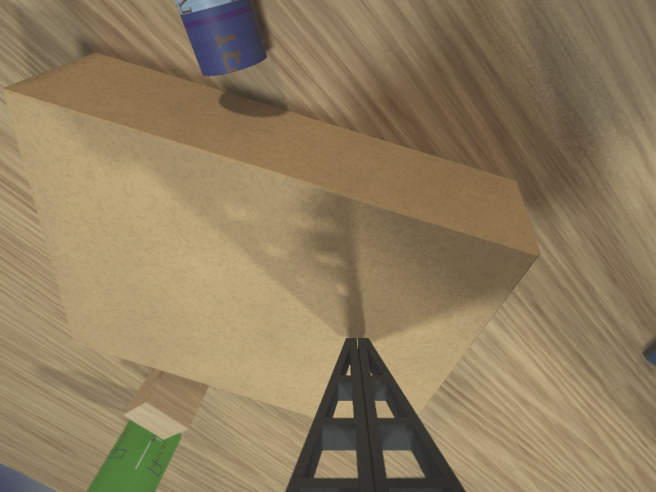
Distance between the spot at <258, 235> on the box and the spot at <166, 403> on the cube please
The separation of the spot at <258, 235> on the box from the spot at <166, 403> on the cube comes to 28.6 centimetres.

28.6 centimetres

